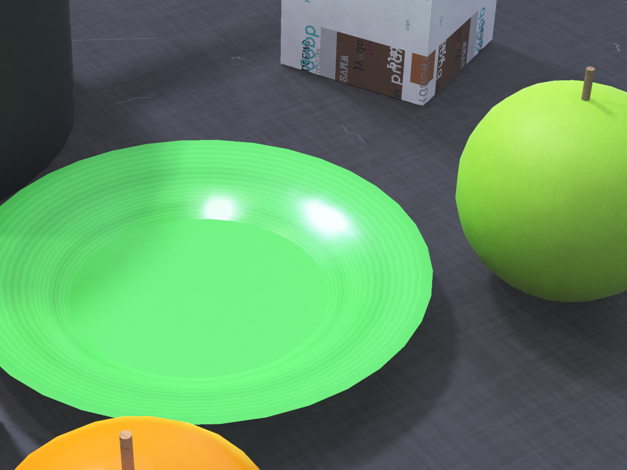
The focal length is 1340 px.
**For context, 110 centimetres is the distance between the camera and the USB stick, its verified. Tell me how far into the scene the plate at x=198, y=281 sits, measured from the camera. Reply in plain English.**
Depth: 42.1 centimetres.

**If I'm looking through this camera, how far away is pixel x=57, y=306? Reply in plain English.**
Maybe 40.5 centimetres.

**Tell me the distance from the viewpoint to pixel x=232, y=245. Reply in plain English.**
Approximately 43.7 centimetres.

